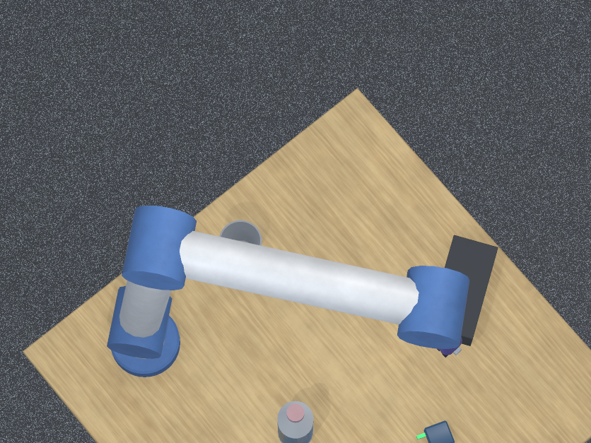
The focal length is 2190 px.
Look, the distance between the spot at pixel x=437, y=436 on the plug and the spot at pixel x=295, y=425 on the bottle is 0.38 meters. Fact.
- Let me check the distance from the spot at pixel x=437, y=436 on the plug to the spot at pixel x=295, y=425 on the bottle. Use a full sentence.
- The Euclidean distance from the spot at pixel x=437, y=436 on the plug to the spot at pixel x=295, y=425 on the bottle measures 0.38 meters.
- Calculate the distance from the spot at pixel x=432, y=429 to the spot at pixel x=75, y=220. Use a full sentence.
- The straight-line distance between the spot at pixel x=432, y=429 and the spot at pixel x=75, y=220 is 1.67 meters.
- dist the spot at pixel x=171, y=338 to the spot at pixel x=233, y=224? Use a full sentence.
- Going straight from the spot at pixel x=171, y=338 to the spot at pixel x=233, y=224 covers 0.31 meters.
